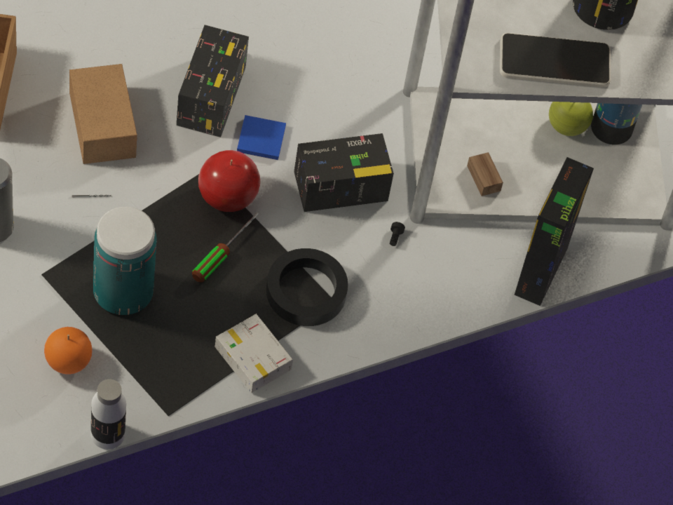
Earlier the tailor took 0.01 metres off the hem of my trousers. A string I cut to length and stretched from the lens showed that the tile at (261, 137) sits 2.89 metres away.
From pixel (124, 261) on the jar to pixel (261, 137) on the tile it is 0.32 metres.
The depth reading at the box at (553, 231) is 2.68 metres.
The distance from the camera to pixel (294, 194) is 2.86 metres.
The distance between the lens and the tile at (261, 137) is 2.89 metres.
